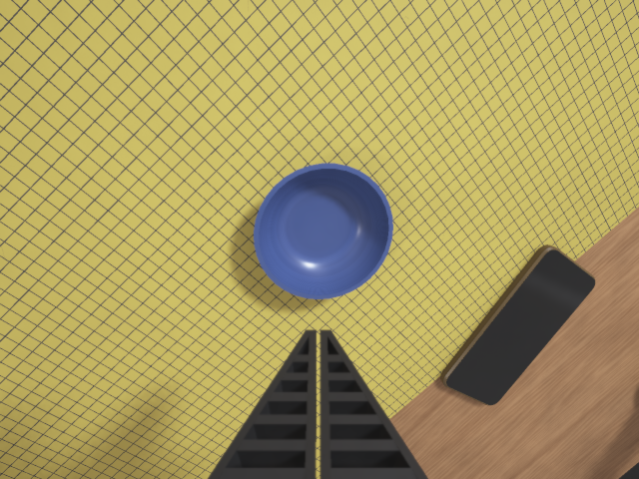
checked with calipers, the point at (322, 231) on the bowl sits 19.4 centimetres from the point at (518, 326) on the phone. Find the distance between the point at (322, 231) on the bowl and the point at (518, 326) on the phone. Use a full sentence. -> Measured point to point, the point at (322, 231) on the bowl and the point at (518, 326) on the phone are 19.4 centimetres apart.
